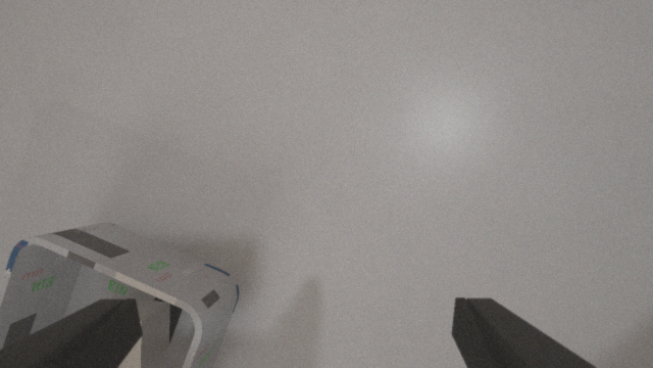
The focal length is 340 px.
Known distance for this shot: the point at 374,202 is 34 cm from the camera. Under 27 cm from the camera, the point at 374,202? nope
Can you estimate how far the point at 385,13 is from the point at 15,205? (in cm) 45 cm
